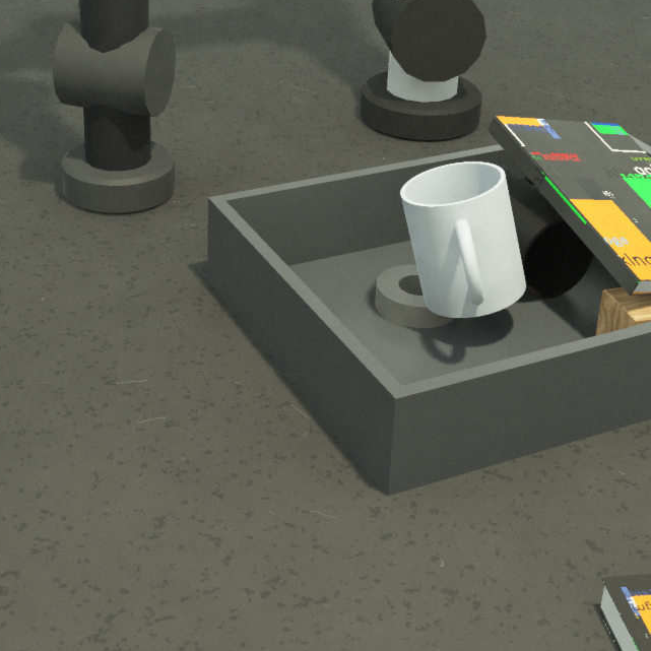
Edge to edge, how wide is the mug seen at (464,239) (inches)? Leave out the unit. 3
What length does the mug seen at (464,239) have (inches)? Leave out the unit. 4.7
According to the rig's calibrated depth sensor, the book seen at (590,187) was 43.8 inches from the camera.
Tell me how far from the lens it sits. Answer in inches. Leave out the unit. 43.8
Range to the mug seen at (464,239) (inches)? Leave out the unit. 39.2
